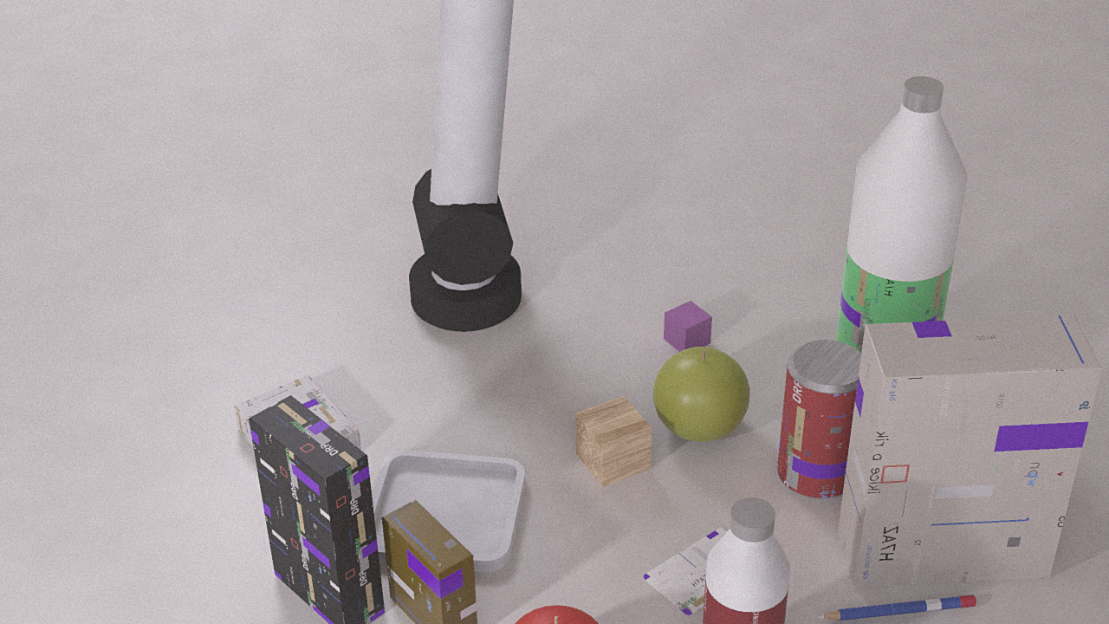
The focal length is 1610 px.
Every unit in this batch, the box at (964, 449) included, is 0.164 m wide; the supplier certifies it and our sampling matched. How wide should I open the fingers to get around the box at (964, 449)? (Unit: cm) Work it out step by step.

Physical size ≈ 16.4 cm (your figure)
There's nothing to calculate: the width is 16.4 cm.
